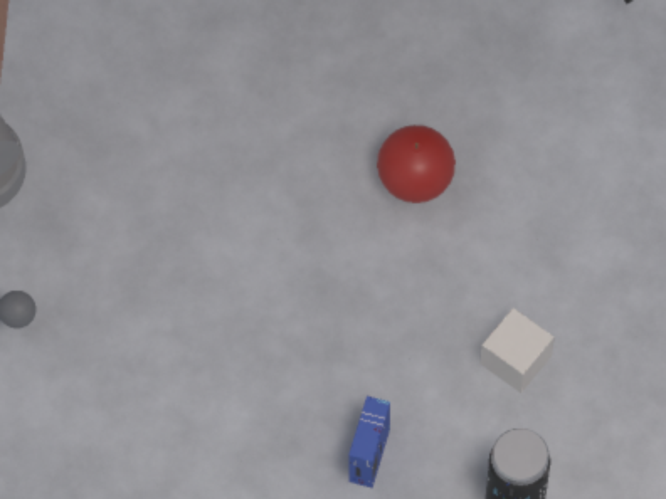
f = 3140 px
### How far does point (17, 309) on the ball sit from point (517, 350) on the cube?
1.7 feet.

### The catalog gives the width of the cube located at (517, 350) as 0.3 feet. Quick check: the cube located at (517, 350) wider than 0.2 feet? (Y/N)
Y.

